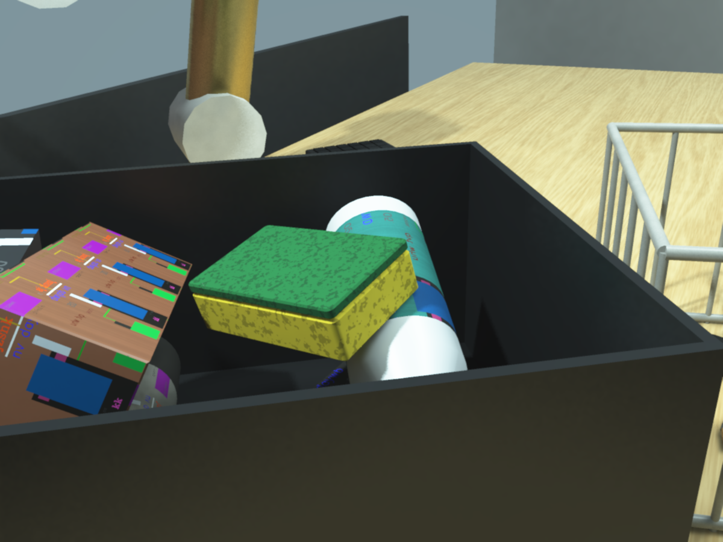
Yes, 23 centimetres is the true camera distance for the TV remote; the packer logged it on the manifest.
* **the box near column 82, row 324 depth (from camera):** 28.6 centimetres
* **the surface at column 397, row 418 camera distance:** 24.8 centimetres
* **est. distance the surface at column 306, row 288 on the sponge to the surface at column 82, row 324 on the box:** 11.3 centimetres
